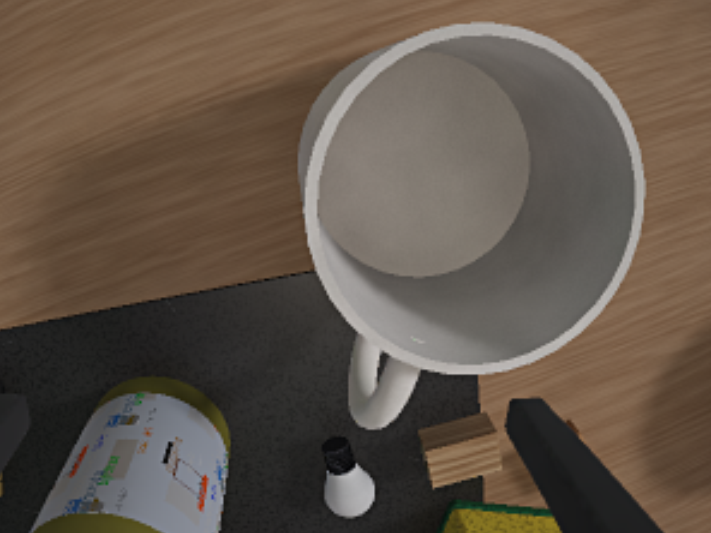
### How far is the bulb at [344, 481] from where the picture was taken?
24.9 centimeters

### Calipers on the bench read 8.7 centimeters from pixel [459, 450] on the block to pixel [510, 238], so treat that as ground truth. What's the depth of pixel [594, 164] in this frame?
17.8 centimeters

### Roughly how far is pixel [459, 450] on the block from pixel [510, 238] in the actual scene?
8.7 centimeters

